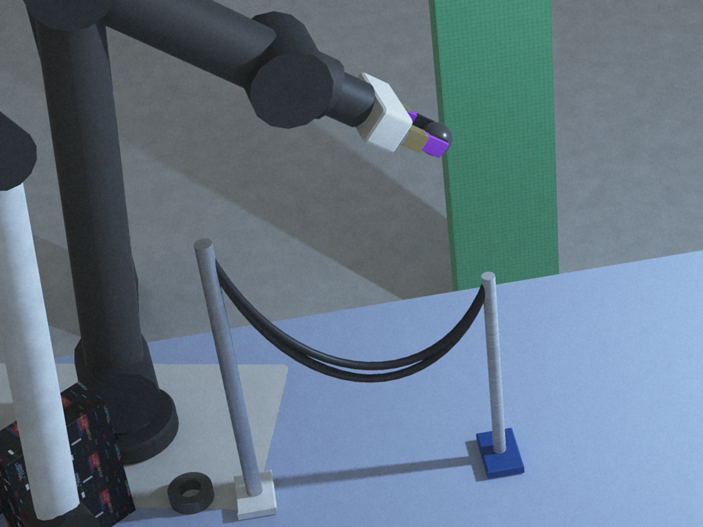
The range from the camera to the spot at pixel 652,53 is 4.46 m.
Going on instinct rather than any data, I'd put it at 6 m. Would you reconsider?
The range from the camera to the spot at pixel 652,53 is 4.46 m.
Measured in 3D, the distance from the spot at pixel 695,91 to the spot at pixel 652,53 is 0.25 m.
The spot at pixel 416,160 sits 4.14 m from the camera.
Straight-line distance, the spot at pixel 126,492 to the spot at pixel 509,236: 1.56 m.
